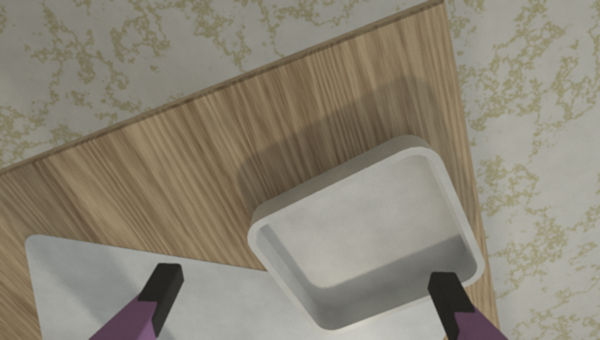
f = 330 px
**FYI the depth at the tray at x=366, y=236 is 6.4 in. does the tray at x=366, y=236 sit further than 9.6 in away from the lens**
No

